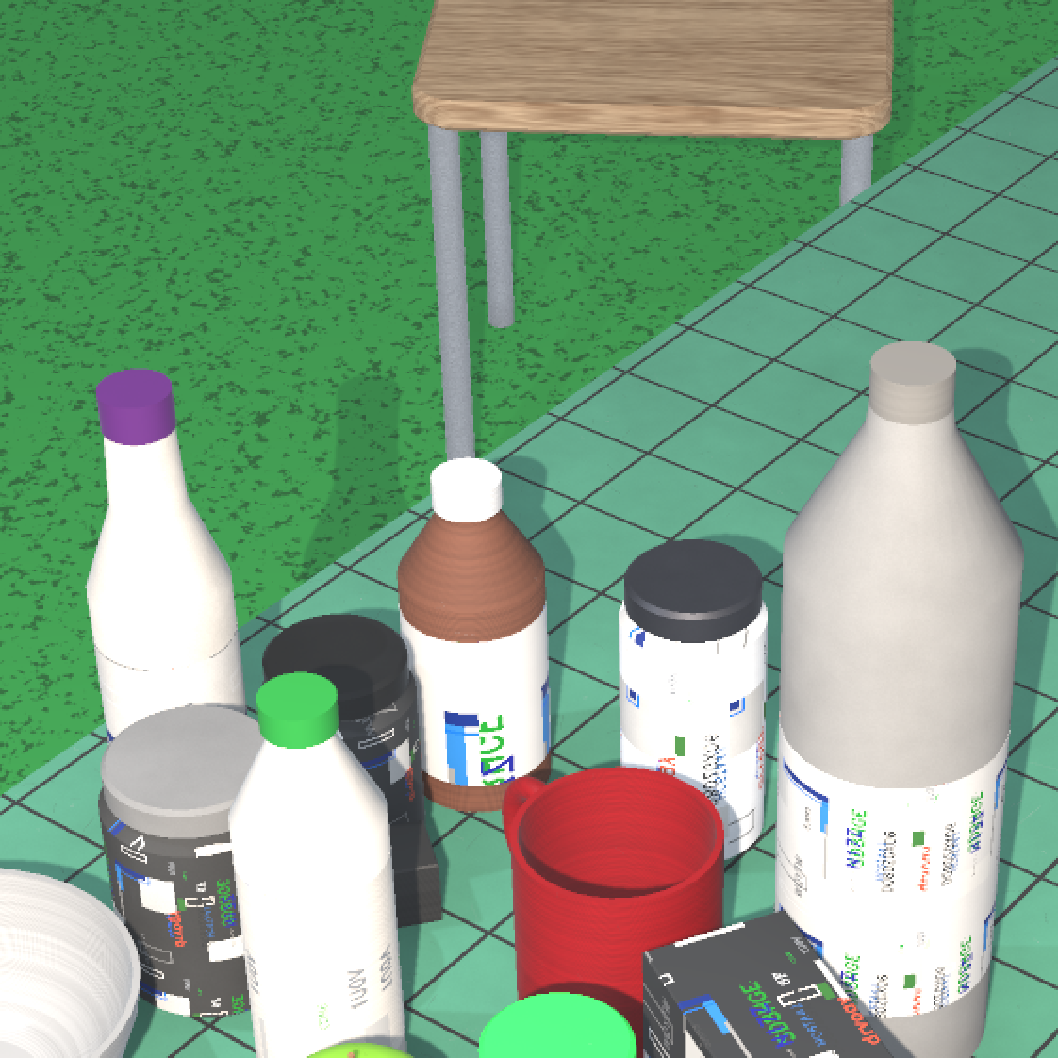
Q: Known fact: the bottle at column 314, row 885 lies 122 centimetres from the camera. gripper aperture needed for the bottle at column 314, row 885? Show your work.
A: Depth ≈ 122.0 cm (from the question)
Endpoints: (236, 886), (391, 868)
Span in the image = √((391 - 236)² + (886 - 868)²) = 156 px
Focal length ≈ 3180 px
Physical span = depth · span in the image / focal length = 122.0 · 156 / 3180 = 6.0 cm
